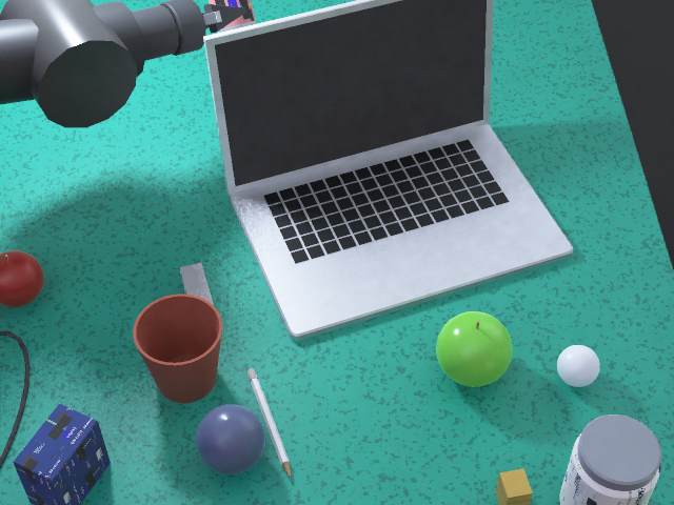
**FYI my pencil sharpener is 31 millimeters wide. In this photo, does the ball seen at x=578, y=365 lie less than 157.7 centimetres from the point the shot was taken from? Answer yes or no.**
Yes

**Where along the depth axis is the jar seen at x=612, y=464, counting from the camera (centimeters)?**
98.8 centimetres

